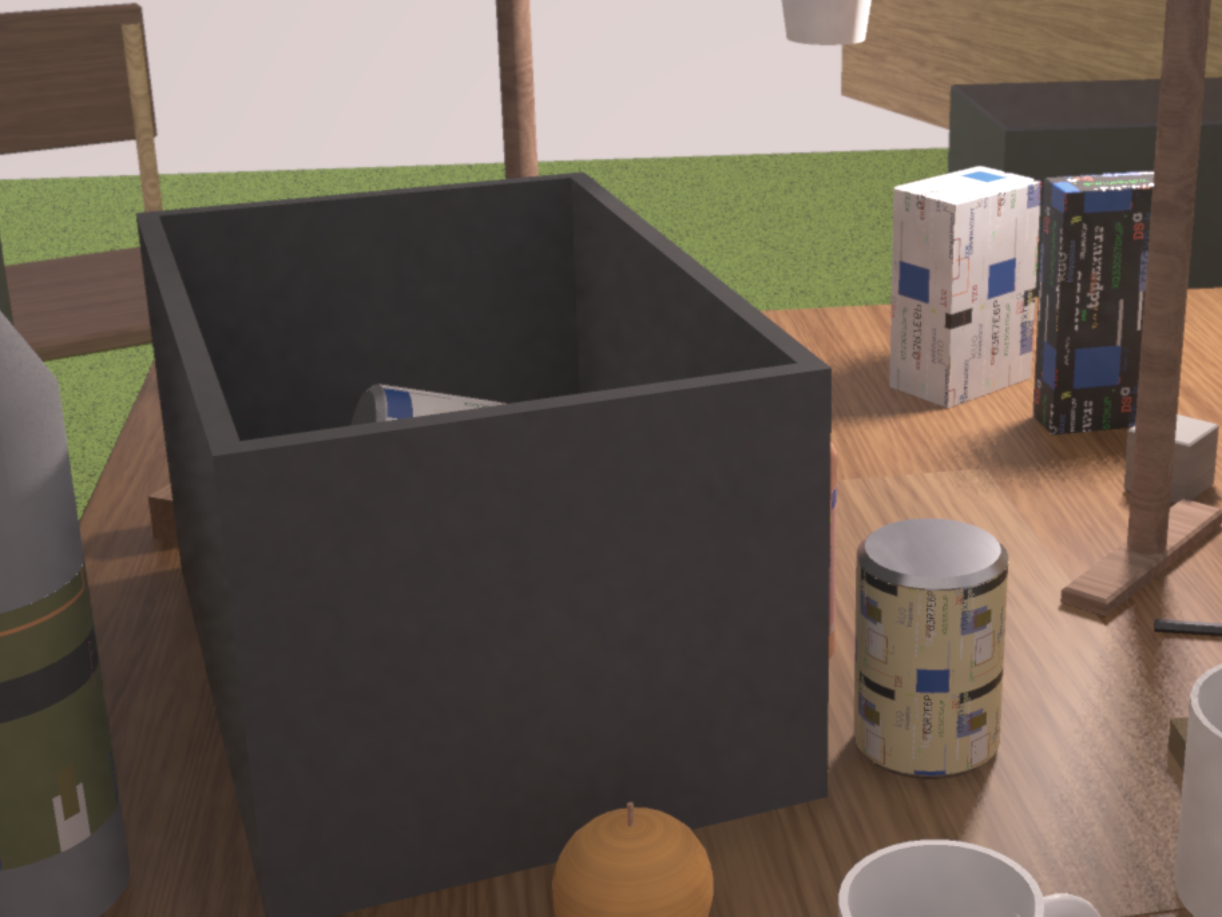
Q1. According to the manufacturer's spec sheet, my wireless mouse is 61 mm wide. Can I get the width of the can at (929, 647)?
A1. ~72 mm

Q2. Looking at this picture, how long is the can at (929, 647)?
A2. ~126 mm

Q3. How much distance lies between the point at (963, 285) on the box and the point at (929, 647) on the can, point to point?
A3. ~516 mm

